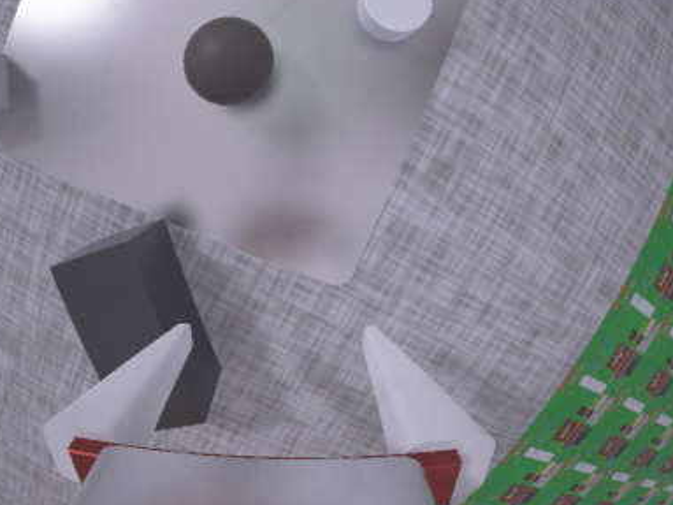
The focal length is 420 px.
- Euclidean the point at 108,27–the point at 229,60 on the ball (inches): 3
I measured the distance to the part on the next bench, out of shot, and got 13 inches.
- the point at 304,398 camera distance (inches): 9
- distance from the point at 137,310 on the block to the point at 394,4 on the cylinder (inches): 7
